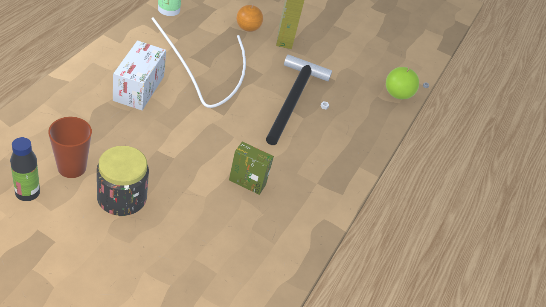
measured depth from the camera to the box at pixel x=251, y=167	49 in
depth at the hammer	58 in
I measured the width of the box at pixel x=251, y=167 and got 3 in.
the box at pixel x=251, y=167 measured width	3 in
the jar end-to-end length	5 in
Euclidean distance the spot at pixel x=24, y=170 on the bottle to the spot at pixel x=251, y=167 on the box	16 in
